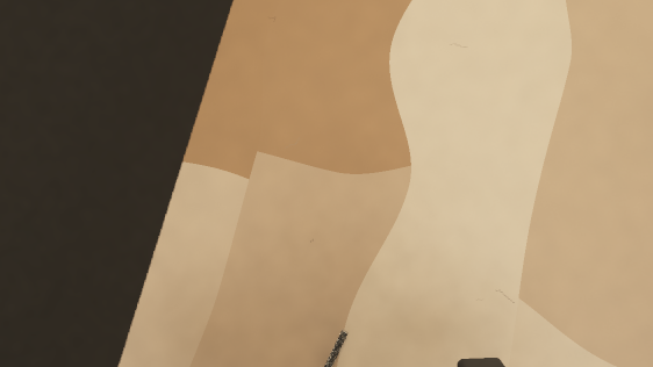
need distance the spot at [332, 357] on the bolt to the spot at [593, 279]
About 9.7 cm.
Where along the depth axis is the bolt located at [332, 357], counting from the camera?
About 19.6 cm.
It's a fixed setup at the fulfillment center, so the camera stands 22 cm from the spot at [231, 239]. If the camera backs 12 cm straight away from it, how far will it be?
34 cm.
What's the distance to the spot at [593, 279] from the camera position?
About 17.5 cm.
